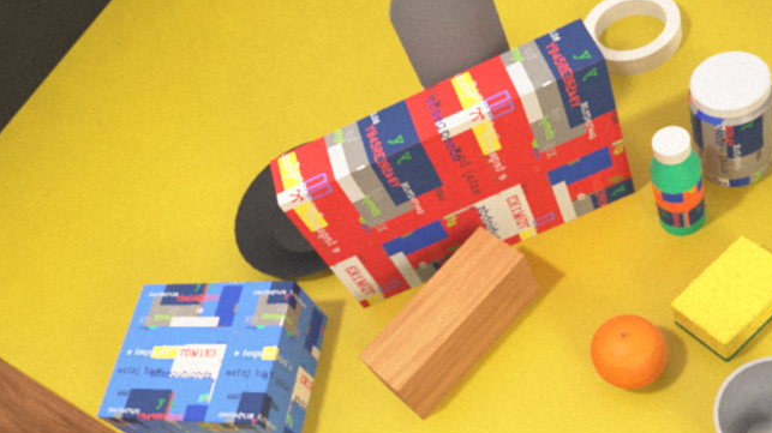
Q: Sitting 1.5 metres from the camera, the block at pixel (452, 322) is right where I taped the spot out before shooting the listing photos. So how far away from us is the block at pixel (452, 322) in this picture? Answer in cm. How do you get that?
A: Distance = 150.0 cm, as given
No estimate is needed, so the answer is 150.0 cm.
